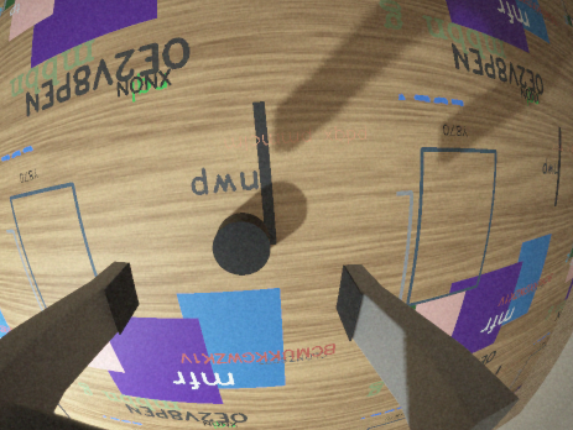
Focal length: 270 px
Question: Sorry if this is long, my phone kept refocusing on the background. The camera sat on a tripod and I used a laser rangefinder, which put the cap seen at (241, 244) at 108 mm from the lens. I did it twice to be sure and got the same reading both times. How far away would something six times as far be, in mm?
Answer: 648 mm

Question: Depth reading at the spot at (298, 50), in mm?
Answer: 102 mm

